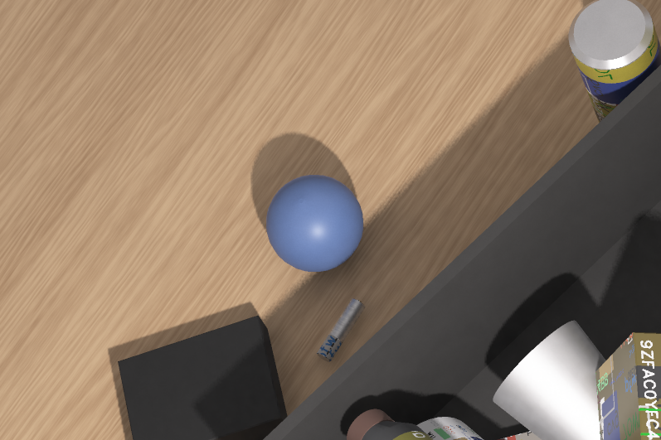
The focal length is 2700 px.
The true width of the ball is 0.06 m.
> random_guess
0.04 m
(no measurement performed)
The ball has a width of 0.06 m.
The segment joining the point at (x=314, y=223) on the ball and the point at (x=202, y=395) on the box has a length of 0.13 m.
